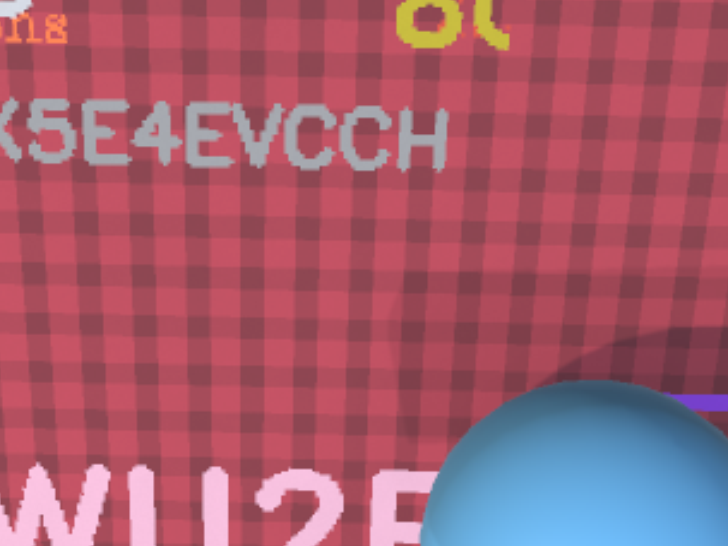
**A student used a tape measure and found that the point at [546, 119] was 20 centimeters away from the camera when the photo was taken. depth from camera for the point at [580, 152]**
20.2 centimeters

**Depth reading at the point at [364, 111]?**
19.9 centimeters

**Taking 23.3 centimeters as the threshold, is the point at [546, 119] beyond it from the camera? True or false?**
false

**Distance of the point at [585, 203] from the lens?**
20.5 centimeters

